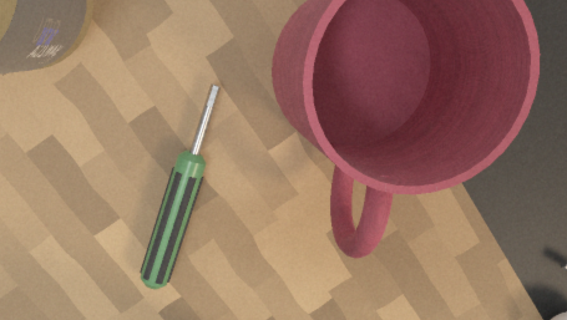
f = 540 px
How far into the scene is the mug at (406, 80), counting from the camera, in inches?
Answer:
Somewhere near 10.6 in.
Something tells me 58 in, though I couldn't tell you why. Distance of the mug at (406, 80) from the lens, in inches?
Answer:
That's 10.6 in.
